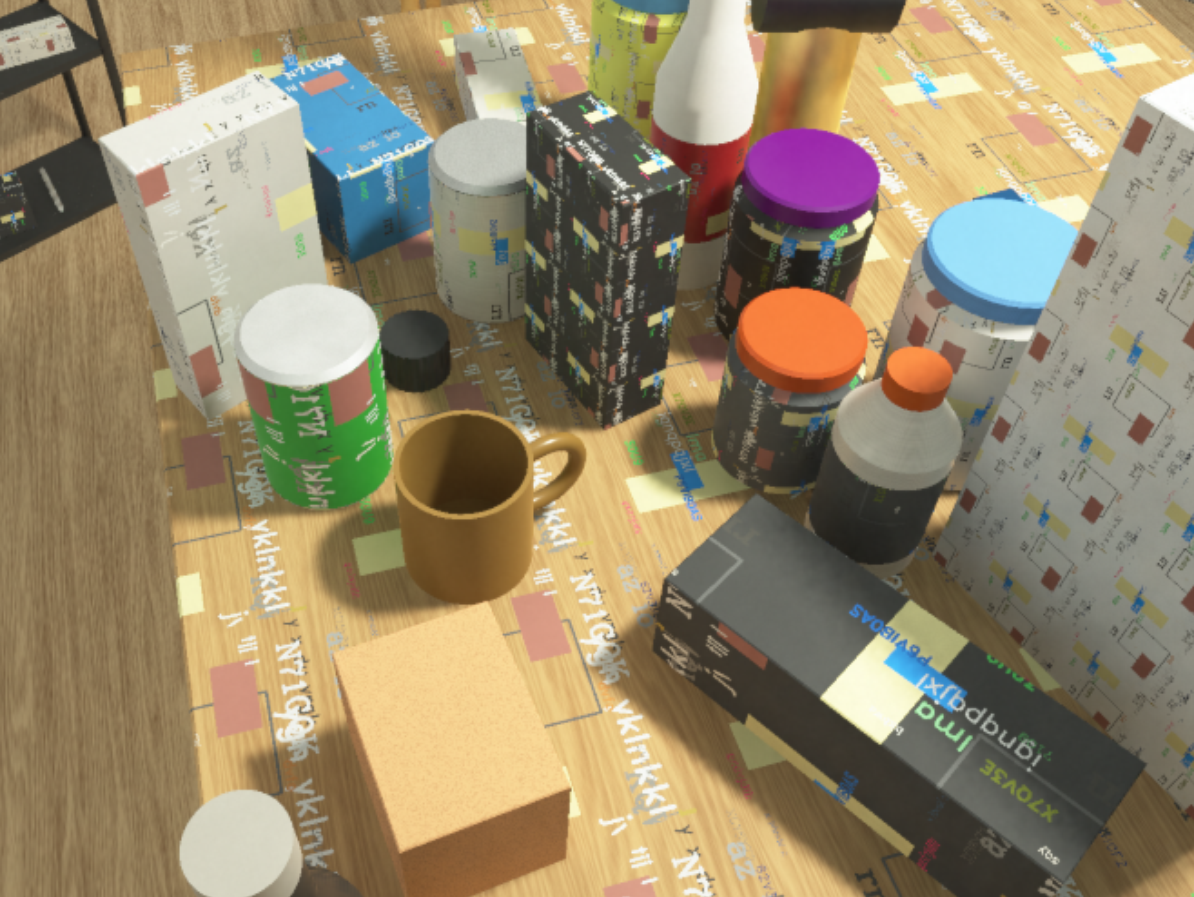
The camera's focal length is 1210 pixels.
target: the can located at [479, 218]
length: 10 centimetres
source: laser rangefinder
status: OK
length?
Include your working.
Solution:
Actual size ≈ 10.0 cm (your figure)
No estimate is needed, so the answer is 10.0 cm.
